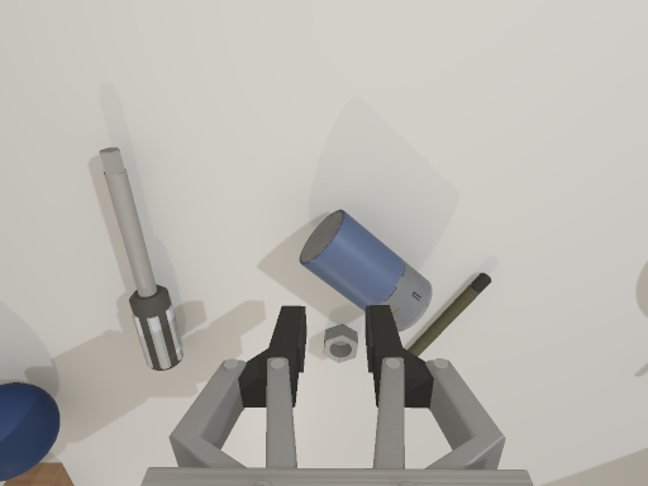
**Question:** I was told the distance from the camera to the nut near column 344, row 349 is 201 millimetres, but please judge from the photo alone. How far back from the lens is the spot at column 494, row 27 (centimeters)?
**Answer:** 17.2 centimetres.

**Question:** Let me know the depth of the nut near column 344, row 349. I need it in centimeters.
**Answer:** 25.5 centimetres.

